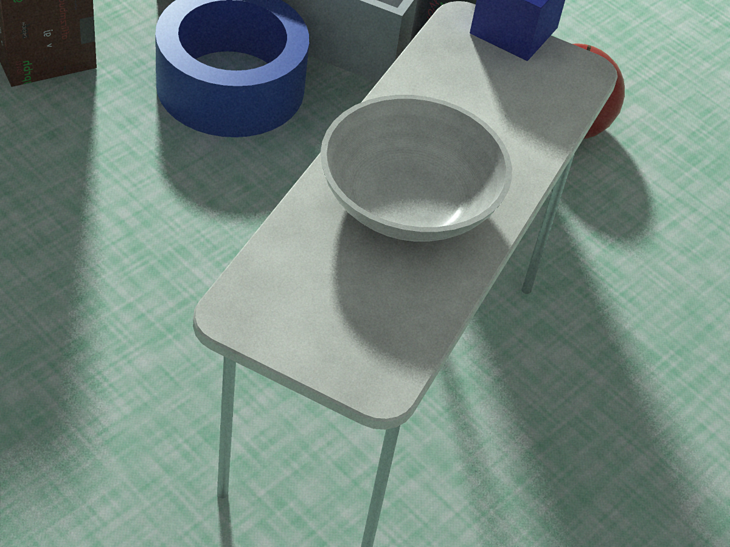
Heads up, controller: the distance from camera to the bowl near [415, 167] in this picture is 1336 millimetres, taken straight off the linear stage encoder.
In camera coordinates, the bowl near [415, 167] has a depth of 1336 millimetres.
